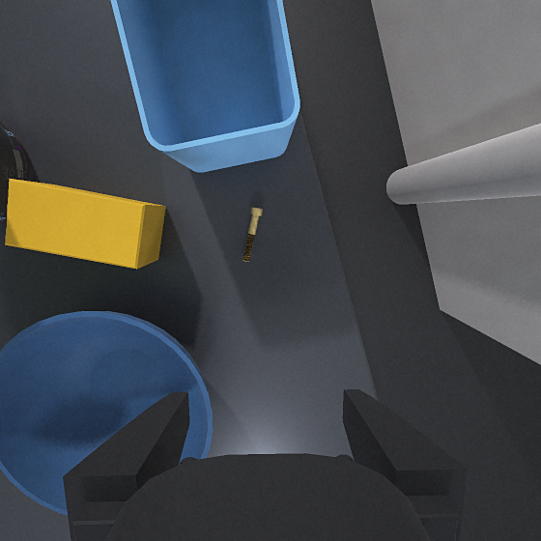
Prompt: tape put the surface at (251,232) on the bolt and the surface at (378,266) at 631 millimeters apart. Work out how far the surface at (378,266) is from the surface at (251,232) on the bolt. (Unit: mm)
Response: 631

